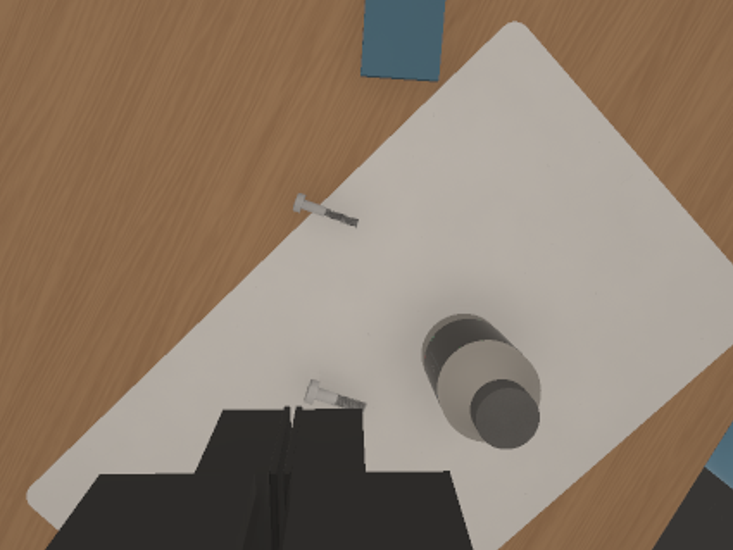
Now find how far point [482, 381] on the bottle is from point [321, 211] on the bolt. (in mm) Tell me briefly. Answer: Straight-line distance, point [321, 211] on the bolt to point [482, 381] on the bottle: 140 mm.
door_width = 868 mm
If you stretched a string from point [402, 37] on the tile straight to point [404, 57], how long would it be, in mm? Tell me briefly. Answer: Between point [402, 37] on the tile and point [404, 57], the distance is 12 mm.
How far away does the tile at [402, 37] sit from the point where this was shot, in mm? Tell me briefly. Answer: The tile at [402, 37] has a depth from the camera of 370 mm.
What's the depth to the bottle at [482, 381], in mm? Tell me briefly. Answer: The distance from the camera to the bottle at [482, 381] is 312 mm.
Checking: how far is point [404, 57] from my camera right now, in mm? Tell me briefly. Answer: Along the camera's viewing axis, point [404, 57] is 372 mm out.
